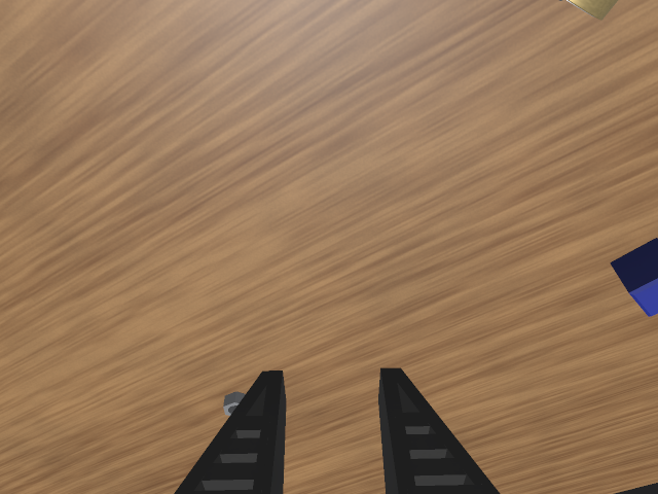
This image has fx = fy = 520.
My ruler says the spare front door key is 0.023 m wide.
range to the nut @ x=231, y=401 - 0.268 m
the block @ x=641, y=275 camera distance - 0.202 m
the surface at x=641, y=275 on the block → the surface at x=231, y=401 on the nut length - 0.195 m
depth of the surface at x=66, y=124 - 0.171 m
